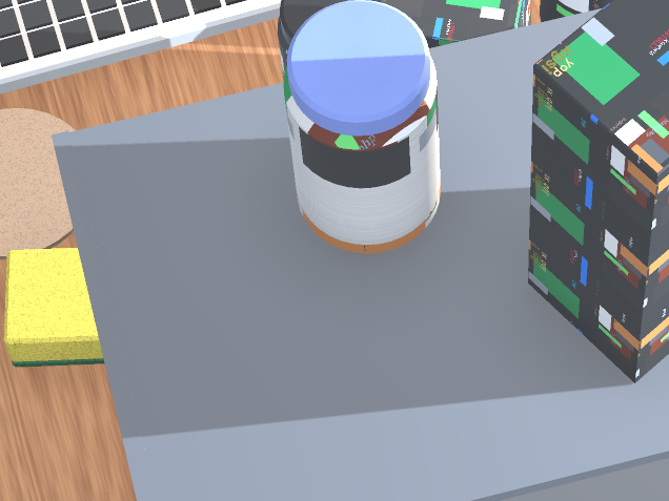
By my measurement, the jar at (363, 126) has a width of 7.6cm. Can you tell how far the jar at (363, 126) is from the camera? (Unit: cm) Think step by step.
Actual span: about 7.6 cm (as stated)
Edge pixels: (290, 132), (438, 121)
Span in the image = sqrt((438 - 290)^2 + (132 - 121)^2) = 148 px
Focal length: about 2840 px
Distance from the camera = focal length * actual span / span in the image = 2840 * 7.6 / 148 = 145.8 cm
